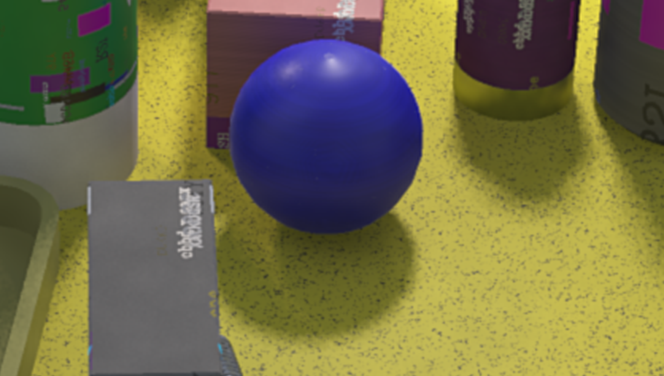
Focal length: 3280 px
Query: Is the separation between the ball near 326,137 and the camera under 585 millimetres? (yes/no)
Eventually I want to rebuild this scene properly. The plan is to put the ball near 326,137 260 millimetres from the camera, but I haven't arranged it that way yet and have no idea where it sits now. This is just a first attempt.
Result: no
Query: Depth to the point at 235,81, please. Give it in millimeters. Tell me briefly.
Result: Estimated at 1262 millimetres.
